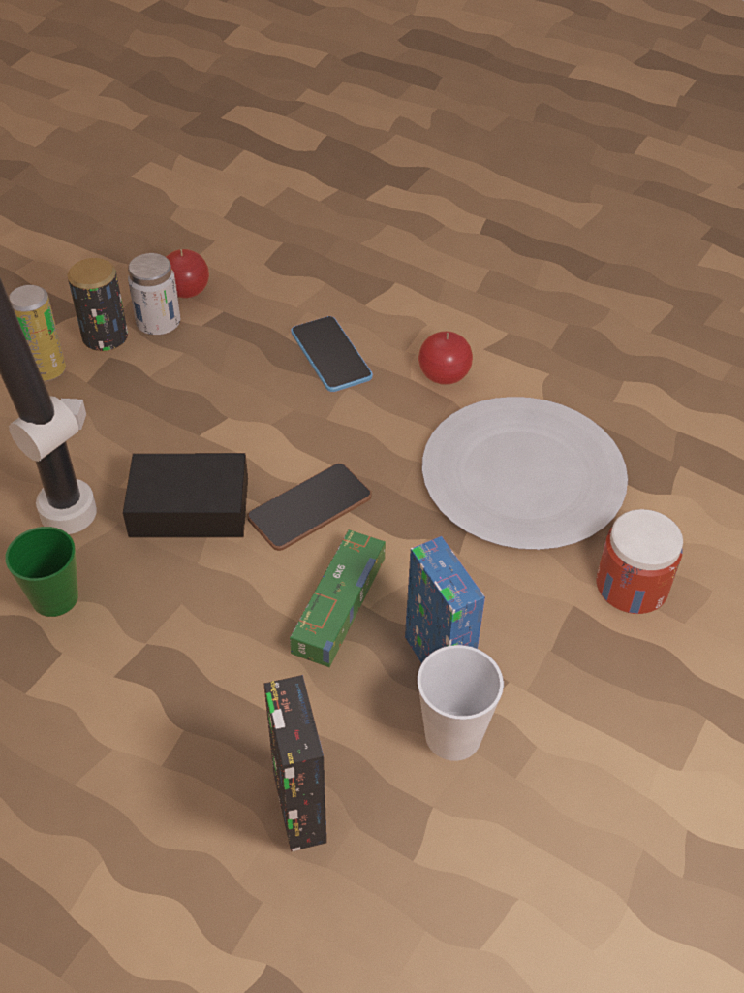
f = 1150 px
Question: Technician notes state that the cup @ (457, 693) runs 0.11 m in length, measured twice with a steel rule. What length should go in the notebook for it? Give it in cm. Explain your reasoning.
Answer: Real size = 11.0 cm (from the question)
No estimate is needed, so the answer is 11.0 cm.
